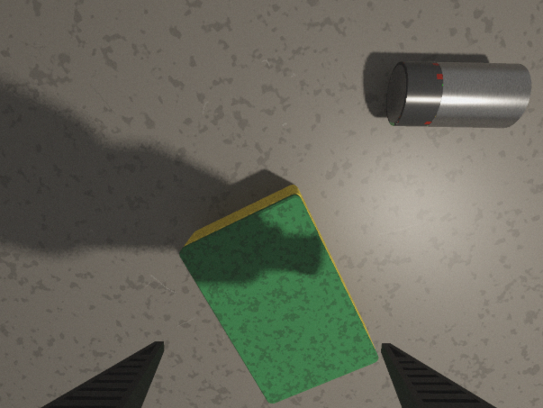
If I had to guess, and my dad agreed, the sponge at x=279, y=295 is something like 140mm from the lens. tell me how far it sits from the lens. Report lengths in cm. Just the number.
19.2
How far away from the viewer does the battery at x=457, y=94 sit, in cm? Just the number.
16.5
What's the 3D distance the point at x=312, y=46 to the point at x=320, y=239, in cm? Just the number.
10.9
